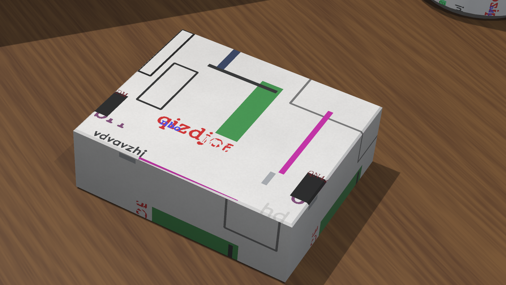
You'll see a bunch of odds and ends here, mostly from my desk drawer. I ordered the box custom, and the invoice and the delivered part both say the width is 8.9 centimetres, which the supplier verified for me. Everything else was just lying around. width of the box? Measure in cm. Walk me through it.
Real size: about 8.9 cm (given)
There's nothing to calculate: the width is 8.9 cm.
